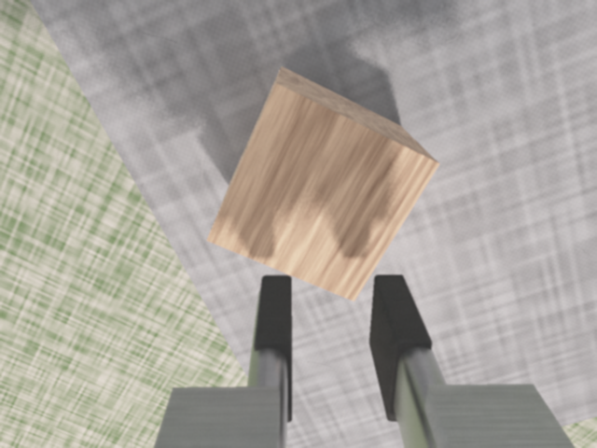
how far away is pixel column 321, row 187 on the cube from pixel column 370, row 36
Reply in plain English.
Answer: Straight line: 6.9 cm.
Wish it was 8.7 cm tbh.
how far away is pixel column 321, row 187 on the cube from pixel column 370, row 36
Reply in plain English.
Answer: Straight line: 6.9 cm.
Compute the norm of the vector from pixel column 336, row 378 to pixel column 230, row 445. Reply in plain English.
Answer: They're about 17.6 cm apart.
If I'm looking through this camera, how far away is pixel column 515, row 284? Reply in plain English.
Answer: Pixel column 515, row 284 sits about 21.1 cm away.
